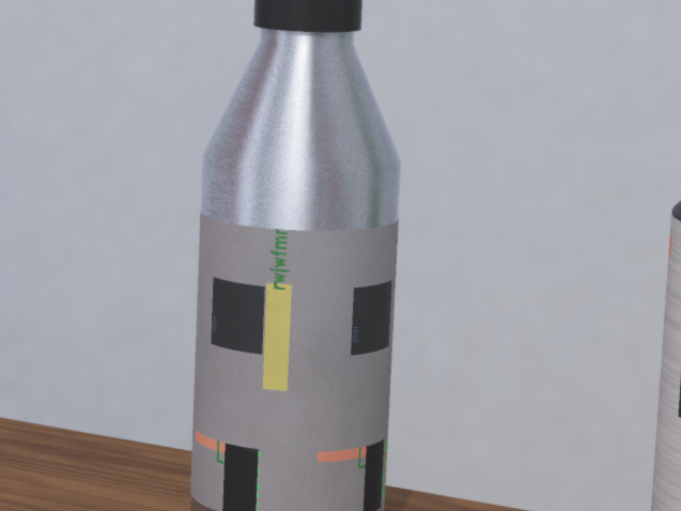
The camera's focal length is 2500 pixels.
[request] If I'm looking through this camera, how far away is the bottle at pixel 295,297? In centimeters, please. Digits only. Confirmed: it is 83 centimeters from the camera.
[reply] 83
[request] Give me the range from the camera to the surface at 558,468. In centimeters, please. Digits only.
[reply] 397.5
